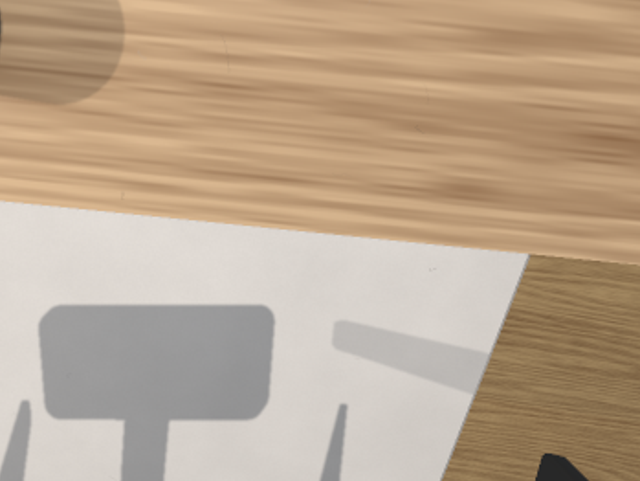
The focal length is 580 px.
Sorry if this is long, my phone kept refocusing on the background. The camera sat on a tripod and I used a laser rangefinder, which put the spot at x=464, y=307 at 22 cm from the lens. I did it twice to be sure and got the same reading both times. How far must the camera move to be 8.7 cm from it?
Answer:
That comes to 13.3 cm.
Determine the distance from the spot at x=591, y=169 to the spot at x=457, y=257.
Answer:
It comes to 4.9 cm.
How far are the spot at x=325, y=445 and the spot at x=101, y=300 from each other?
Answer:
10.6 cm
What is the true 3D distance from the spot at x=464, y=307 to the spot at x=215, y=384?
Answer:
It comes to 9.6 cm.
